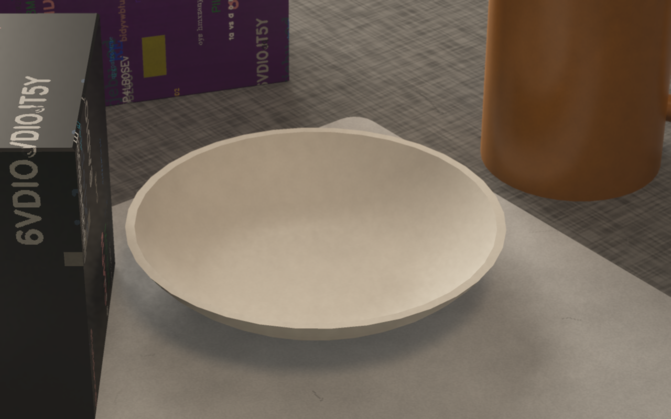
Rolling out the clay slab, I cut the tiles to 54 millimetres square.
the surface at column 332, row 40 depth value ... 784 millimetres
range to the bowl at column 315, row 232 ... 649 millimetres
